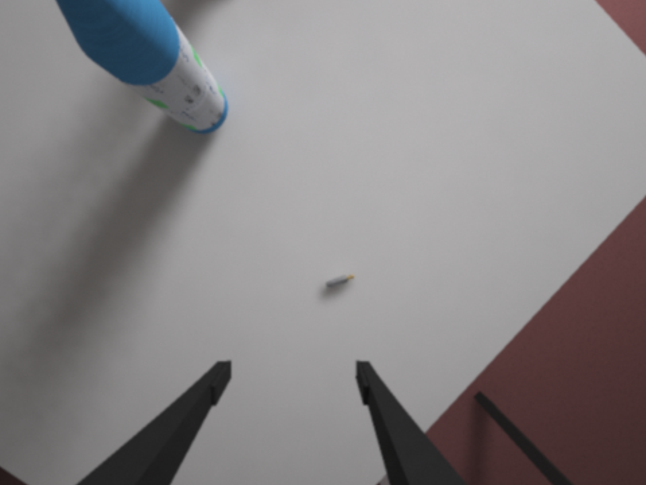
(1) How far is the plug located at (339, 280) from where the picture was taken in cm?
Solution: 35.5 cm
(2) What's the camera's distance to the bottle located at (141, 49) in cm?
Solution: 18.2 cm
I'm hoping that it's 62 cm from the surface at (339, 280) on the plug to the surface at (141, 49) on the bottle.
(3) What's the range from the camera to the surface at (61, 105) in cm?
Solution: 32.3 cm
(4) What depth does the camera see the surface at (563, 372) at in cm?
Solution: 144.2 cm
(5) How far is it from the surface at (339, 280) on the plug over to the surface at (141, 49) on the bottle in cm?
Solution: 29.7 cm
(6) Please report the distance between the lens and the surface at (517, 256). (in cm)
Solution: 37.5 cm
